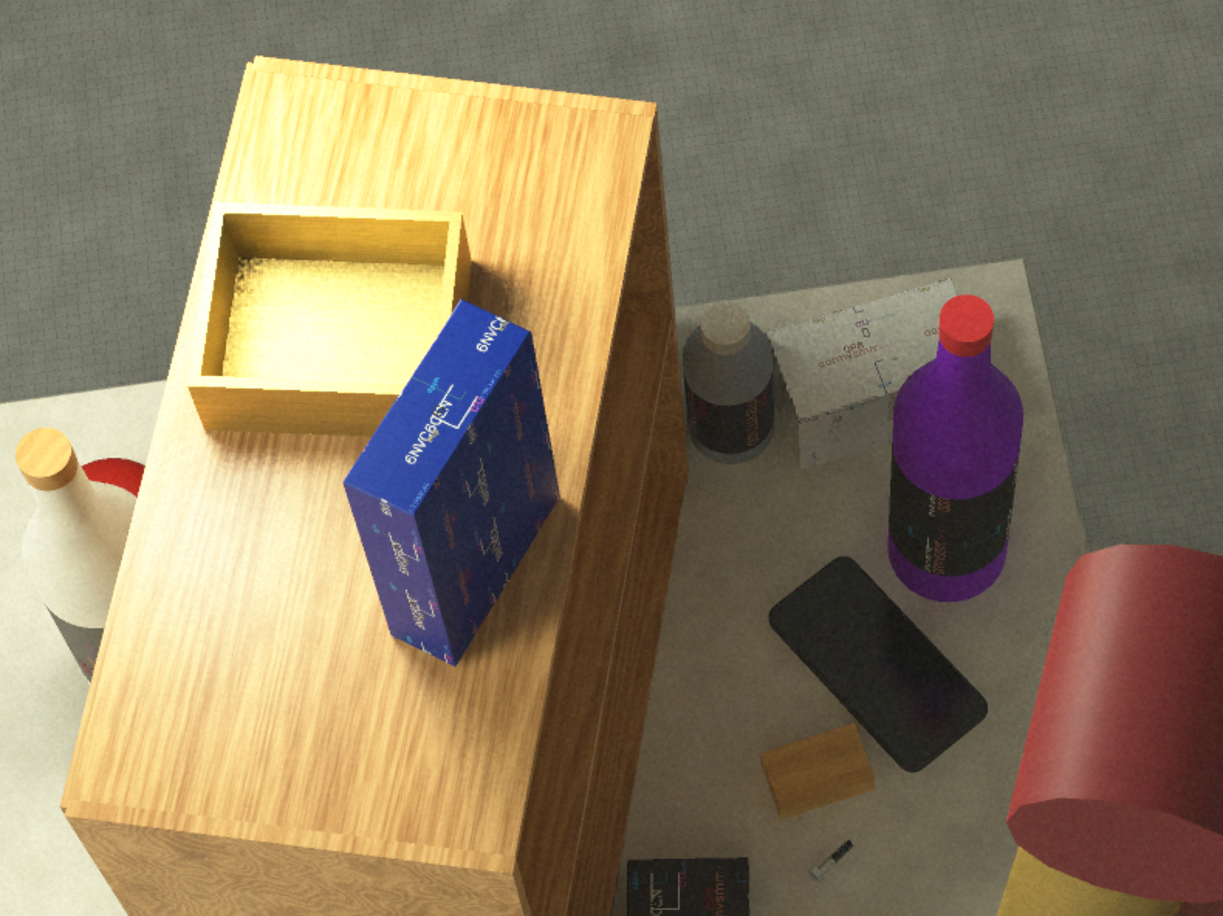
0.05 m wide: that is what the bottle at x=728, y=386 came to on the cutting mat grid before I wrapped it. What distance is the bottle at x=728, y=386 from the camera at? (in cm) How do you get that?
True span = 5.0 cm (from the question)
Edges: (685, 384), (772, 381)
Apparent span = √((772 - 685)² + (384 - 381)²) = 87 px
Focal length ≈ 3160 px
Distance from the camera = focal length × true span / apparent span = 3160 × 5.0 / 87 = 181.6 cm
